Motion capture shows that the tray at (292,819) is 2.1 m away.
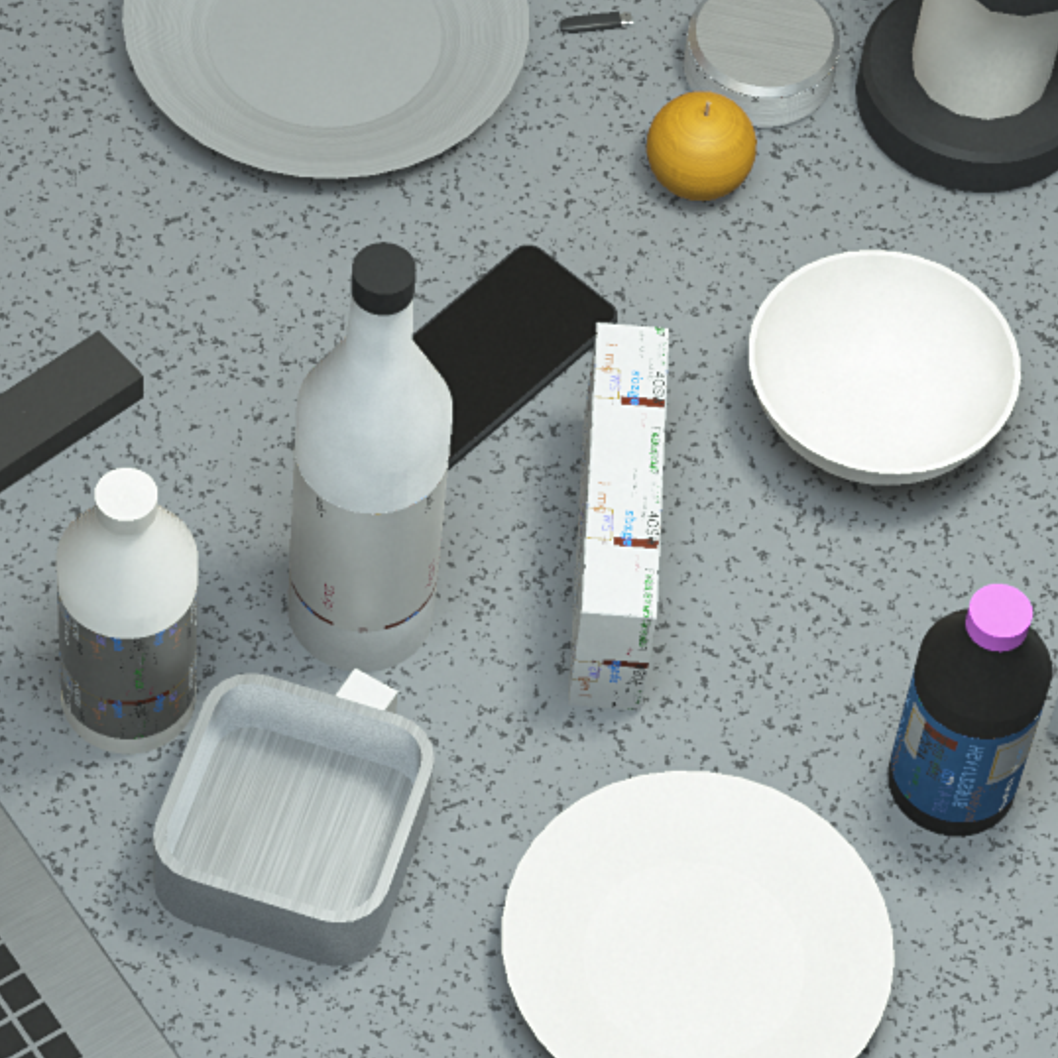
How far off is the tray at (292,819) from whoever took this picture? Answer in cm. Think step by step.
Depth ~ 210.0 cm, as given
There's nothing to calculate: the depth is 210.0 cm.
